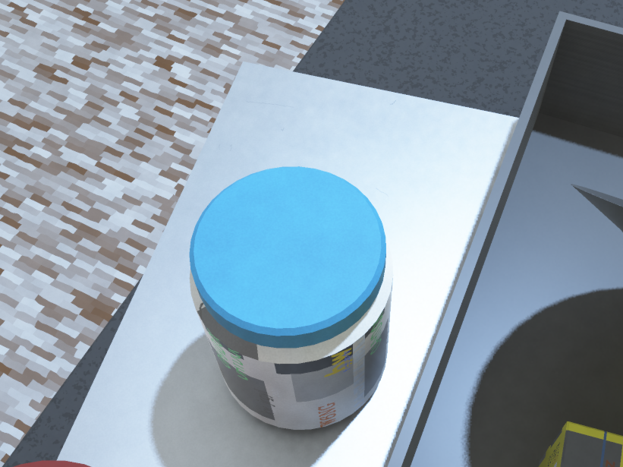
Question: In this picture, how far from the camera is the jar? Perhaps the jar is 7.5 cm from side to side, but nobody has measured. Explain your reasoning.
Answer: Physical size ≈ 7.7 cm
Opposite edges: (192, 298), (391, 298)
Apparent size = 391 - 192 = 199 px
Focal length ≈ 790 px
Depth = focal length * physical size / apparent size = 790 * 7.7 / 199 = 30.6 cm
